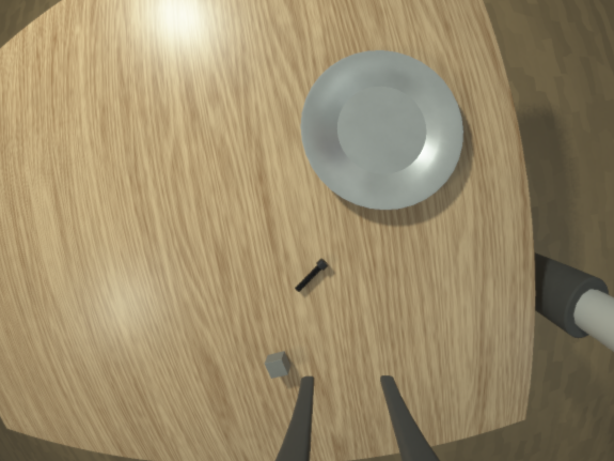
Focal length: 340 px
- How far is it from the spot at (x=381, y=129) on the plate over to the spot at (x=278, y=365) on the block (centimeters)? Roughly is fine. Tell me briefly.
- Roughly 30 cm.
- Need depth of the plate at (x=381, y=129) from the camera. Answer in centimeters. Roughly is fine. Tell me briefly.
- Depth: 35 cm.
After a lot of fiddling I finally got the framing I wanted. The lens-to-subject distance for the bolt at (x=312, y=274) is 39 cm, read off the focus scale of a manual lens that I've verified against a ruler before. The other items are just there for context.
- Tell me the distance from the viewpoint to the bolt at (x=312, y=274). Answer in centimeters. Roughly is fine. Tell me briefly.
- Based on your figure, 39 cm.
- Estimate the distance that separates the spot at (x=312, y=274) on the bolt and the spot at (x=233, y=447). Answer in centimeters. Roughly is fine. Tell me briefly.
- Straight line: 33 cm.
